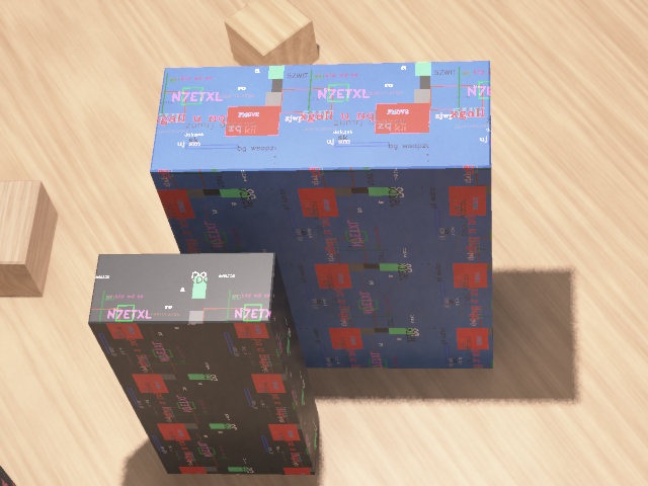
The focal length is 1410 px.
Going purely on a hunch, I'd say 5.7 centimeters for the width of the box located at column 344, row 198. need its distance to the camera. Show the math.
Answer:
True span: about 15.4 cm
Edges: (168, 217), (491, 214)
Apparent span = sqrt((491 - 168)^2 + (217 - 214)^2) = 323 px
Depth = focal length * true span / apparent span = 1410 * 15.4 / 323 = 67.2 cm
